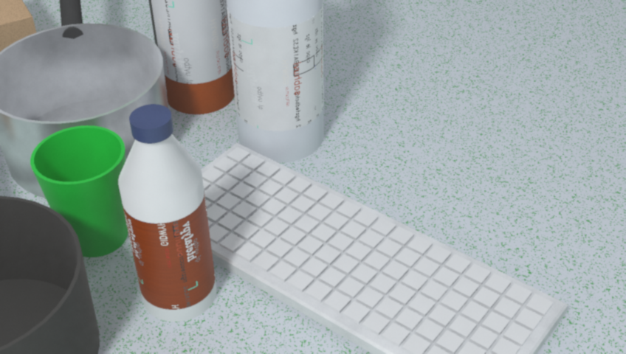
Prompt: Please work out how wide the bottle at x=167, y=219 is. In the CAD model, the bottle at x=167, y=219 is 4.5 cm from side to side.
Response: 4.5 cm

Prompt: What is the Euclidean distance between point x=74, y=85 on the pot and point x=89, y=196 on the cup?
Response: It comes to 18.8 cm.

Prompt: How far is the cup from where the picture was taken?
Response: 54.7 cm from the camera.

